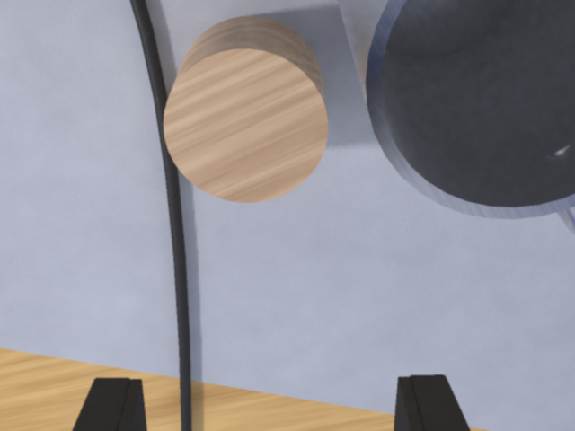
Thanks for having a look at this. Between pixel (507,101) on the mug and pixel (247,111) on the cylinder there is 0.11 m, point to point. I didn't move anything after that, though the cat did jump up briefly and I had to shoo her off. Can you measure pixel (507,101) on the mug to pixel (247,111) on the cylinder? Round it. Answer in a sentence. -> The answer is 0.11 m.
